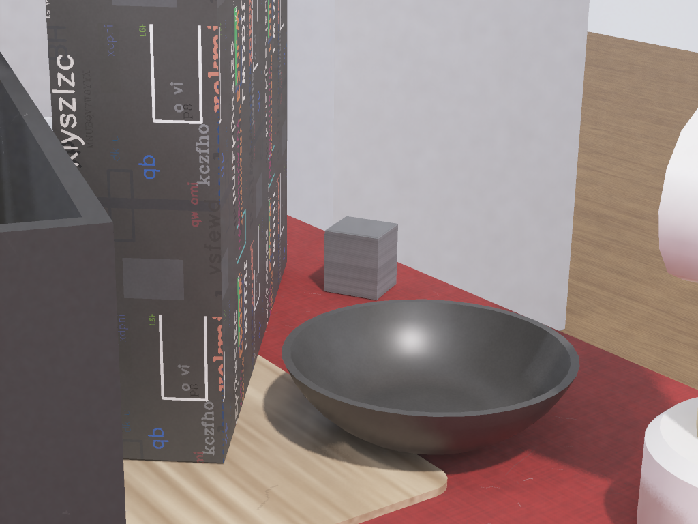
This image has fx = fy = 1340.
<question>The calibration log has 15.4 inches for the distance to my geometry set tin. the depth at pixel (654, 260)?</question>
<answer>122.2 inches</answer>
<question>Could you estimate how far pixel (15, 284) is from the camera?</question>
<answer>11 inches</answer>
